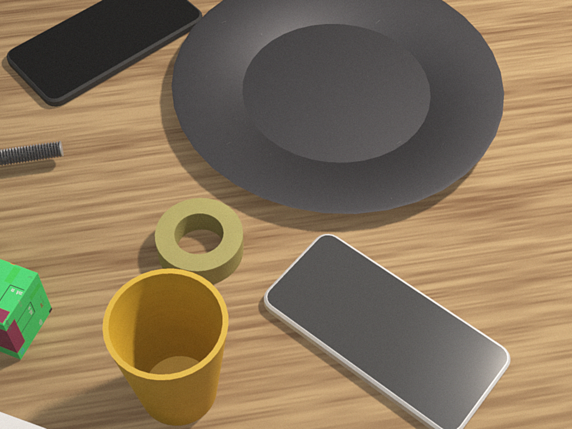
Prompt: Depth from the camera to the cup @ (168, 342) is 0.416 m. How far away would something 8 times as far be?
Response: 3.328 m

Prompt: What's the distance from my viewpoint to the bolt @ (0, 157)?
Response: 0.48 m

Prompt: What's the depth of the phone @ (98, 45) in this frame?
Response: 0.54 m

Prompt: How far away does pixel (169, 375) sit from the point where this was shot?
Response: 0.352 m

